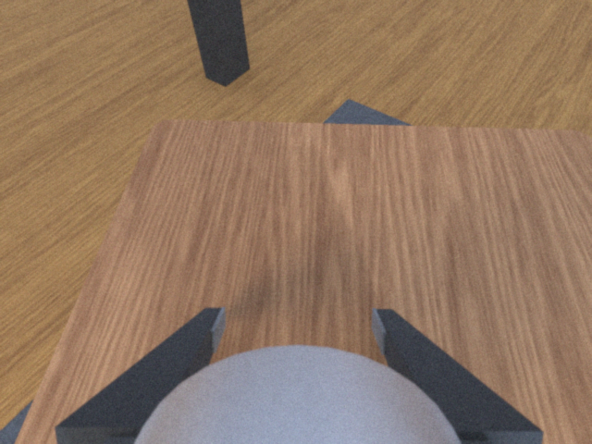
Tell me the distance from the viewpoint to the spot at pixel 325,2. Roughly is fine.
88 inches
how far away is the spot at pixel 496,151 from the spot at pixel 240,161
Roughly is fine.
6 inches
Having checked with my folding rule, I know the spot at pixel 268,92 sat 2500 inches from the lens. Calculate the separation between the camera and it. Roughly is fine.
That 2500 inches doesn't fit this picture. I'd estimate 70 inches.
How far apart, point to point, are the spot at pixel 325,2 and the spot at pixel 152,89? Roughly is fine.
45 inches
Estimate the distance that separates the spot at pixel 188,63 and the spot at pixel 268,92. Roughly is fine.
19 inches
